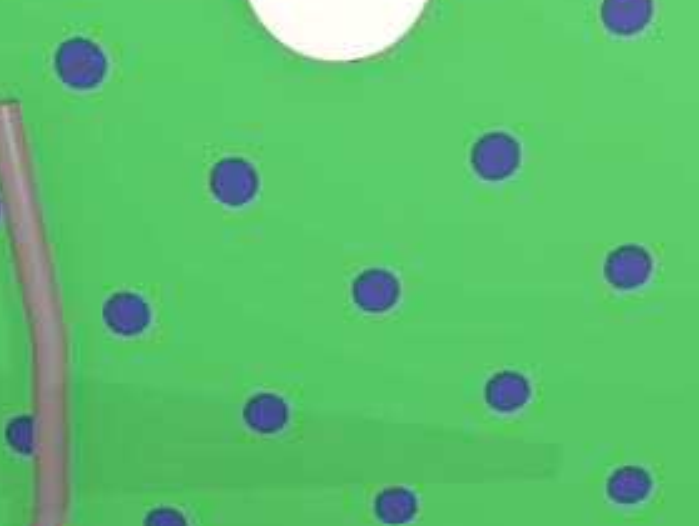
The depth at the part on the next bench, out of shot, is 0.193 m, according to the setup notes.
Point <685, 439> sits 0.146 m from the camera.
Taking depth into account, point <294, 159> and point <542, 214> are 0.031 m apart.
